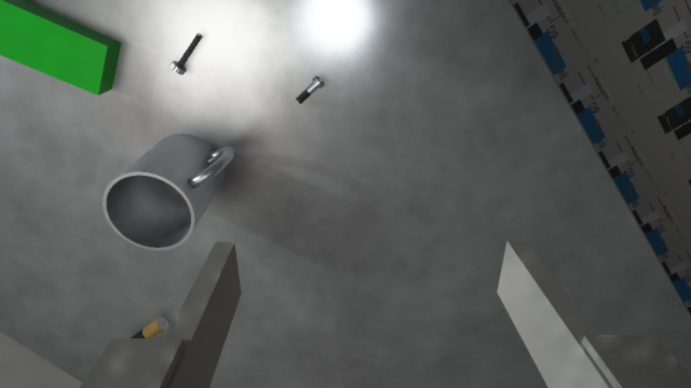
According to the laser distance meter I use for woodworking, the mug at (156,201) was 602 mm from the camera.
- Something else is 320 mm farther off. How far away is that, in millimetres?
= 922
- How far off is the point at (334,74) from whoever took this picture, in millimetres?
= 559
